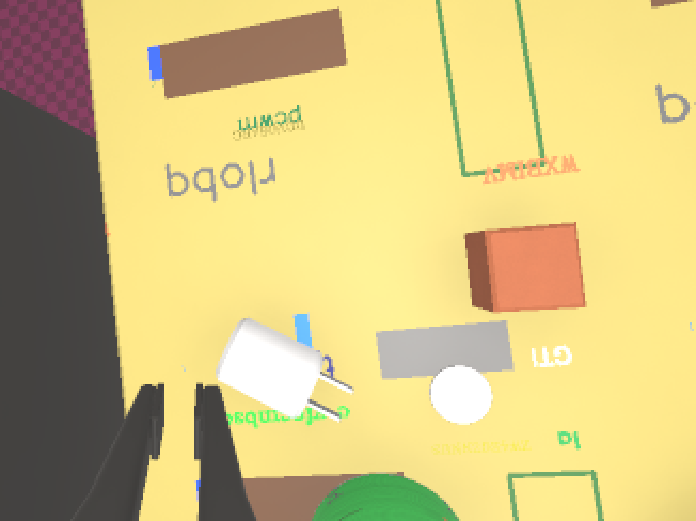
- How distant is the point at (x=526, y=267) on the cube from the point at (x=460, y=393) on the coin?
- I get 6.3 cm.
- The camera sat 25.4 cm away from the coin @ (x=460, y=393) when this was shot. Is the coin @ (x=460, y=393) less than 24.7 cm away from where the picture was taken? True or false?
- False.
